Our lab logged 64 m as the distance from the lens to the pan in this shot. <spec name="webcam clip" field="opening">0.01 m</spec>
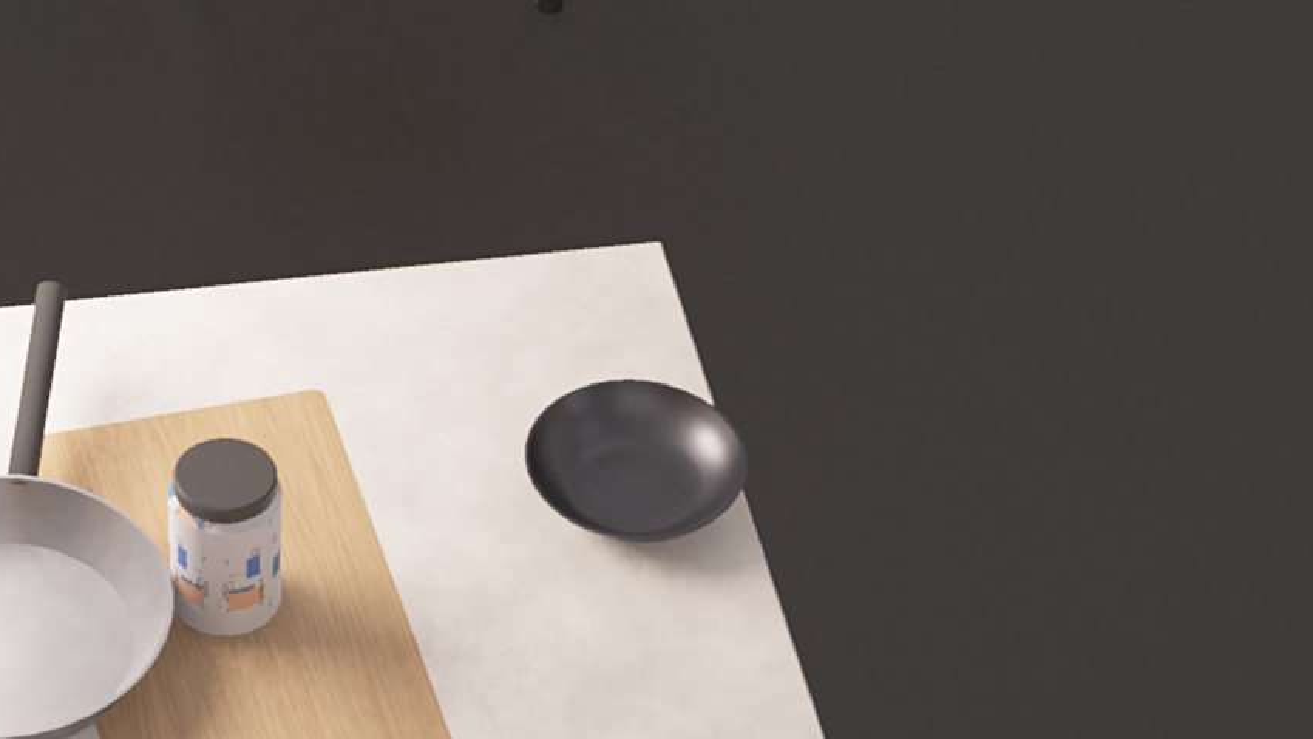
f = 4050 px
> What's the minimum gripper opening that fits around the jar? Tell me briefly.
Approximately 0.07 m.
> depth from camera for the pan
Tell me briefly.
64 m can't be right. It looks like about 2.8 m.
